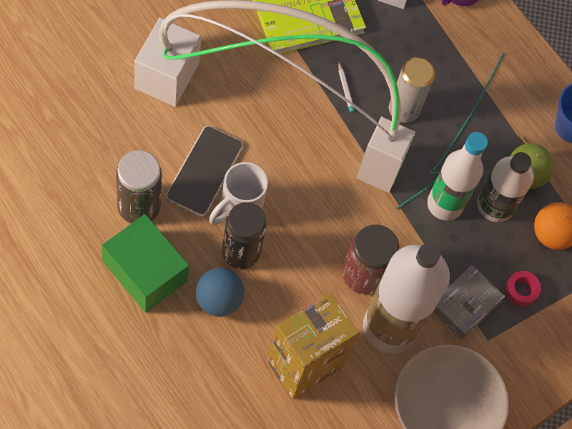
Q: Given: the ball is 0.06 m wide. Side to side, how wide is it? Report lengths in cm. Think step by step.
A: True size = 6.0 cm (given)
No estimate is needed, so the answer is 6.0 cm.
